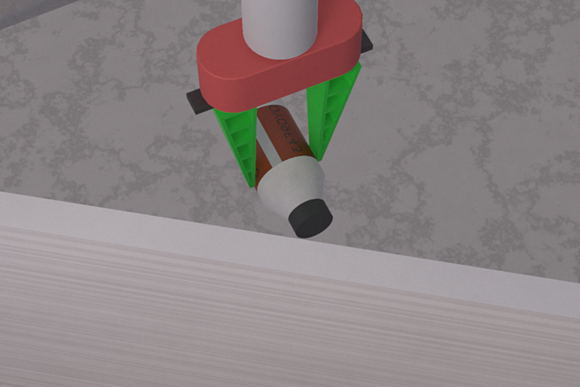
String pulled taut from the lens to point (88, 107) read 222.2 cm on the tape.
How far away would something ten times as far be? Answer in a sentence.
It works out to 2222 cm.
